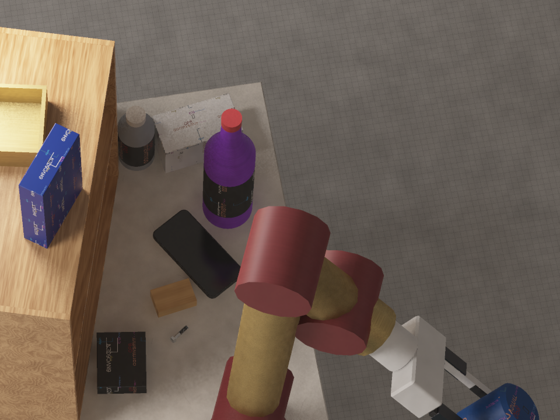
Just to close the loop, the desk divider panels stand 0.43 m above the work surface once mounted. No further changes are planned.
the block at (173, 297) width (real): 0.04 m
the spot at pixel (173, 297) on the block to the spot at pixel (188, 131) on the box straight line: 0.26 m
